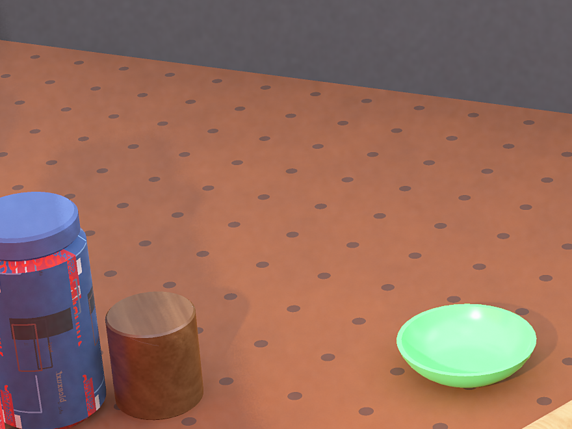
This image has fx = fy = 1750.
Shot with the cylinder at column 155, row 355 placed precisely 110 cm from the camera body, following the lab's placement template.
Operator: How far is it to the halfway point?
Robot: 55 cm
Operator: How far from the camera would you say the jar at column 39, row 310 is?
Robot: around 107.2 cm
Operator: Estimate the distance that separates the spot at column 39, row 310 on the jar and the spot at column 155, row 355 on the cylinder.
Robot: around 8 cm
